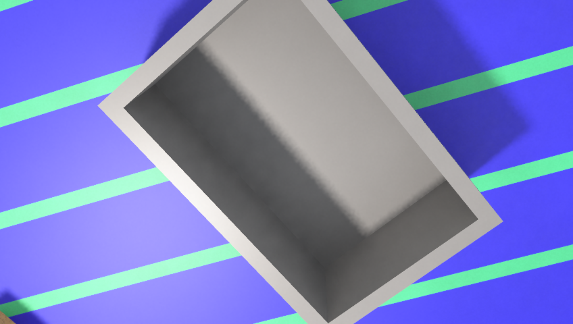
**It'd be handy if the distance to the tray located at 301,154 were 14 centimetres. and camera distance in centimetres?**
About 26.2 centimetres.

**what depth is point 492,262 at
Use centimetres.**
About 28 centimetres.

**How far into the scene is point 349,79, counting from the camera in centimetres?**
About 25.1 centimetres.

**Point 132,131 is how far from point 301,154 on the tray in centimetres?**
About 8.2 centimetres.

